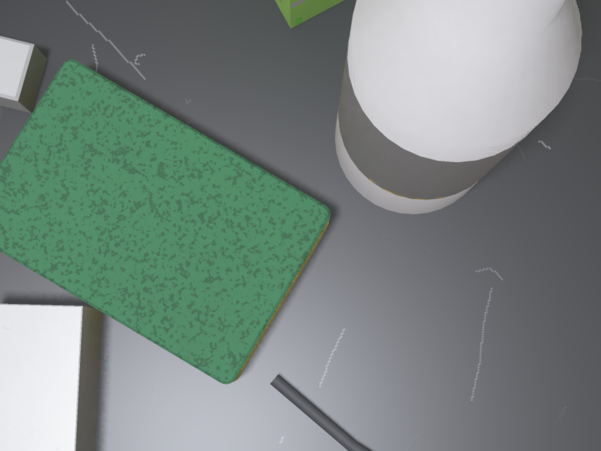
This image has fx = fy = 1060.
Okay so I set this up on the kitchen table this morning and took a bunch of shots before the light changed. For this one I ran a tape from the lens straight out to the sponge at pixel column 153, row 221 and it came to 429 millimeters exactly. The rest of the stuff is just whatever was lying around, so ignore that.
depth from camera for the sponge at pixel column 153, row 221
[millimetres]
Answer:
429
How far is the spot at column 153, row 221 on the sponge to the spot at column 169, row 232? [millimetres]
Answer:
8
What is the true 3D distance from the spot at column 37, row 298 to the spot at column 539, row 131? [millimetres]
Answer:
231
